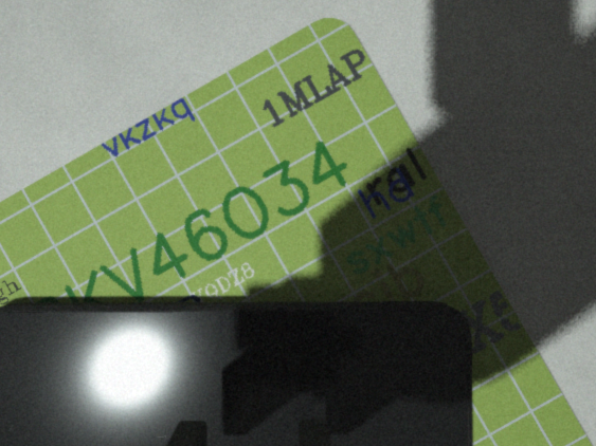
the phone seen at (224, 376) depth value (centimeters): 16.2
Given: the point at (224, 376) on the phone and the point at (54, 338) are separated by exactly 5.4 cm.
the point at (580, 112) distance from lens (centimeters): 17
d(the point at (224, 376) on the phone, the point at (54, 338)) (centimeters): 5.4
